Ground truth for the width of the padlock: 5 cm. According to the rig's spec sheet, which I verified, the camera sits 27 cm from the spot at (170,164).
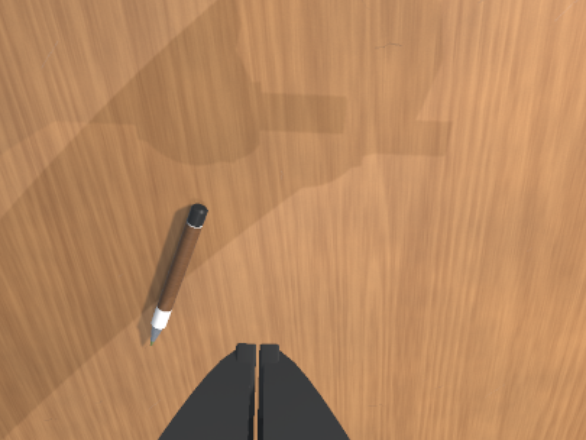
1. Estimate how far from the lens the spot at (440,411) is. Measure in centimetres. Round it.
37 cm
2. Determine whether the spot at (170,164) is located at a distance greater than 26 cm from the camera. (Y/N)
Y
